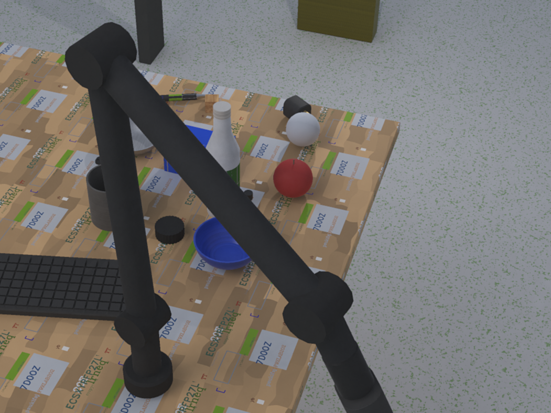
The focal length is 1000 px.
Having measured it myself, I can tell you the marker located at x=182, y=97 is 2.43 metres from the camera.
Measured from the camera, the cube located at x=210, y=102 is 2.39 metres away.
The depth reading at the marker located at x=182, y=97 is 2.43 metres.
